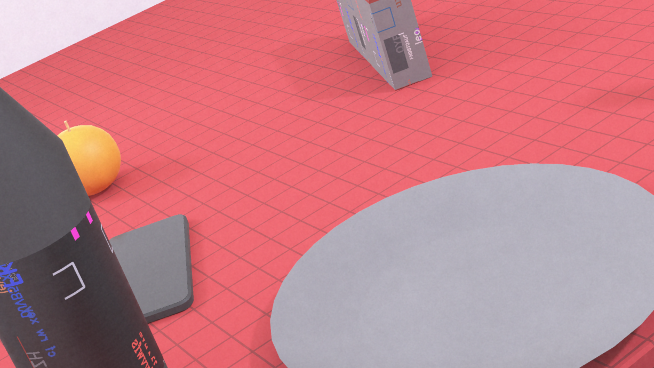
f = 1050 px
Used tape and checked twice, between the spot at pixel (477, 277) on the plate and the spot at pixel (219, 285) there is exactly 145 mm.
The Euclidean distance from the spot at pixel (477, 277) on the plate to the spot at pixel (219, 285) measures 145 mm.
